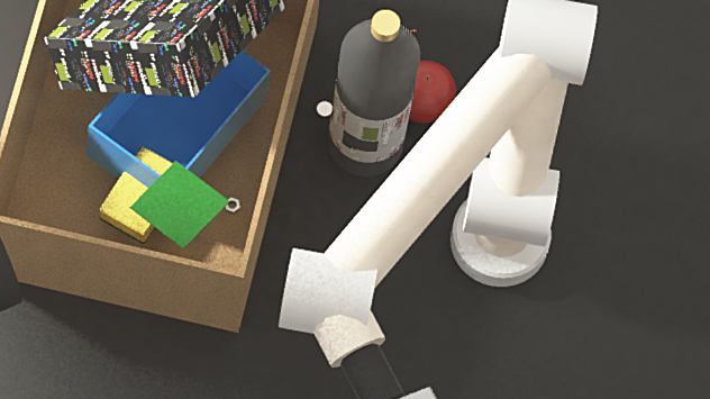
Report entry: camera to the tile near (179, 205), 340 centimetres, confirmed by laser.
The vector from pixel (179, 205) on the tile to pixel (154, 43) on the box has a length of 20 centimetres.
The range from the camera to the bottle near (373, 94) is 333 centimetres.
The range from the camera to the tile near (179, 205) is 340 centimetres.
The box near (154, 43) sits 329 centimetres from the camera.
